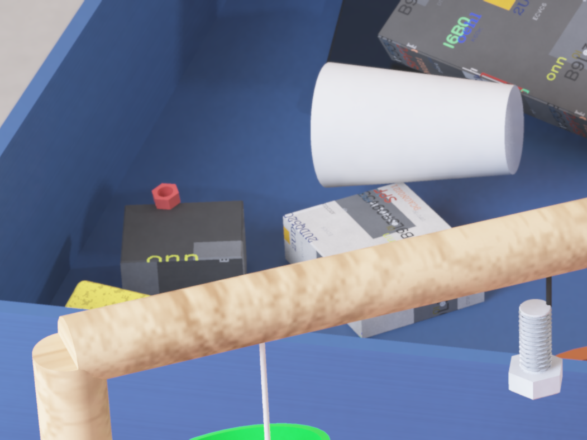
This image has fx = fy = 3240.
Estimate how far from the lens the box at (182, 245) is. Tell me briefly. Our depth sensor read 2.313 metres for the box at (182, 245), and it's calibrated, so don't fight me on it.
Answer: According to the information above, 2.313 metres.
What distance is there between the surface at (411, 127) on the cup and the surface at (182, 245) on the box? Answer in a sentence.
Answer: It comes to 0.19 metres.
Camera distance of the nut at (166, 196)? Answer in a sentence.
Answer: That's 2.368 metres.
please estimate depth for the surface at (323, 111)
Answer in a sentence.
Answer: That's 2.364 metres.
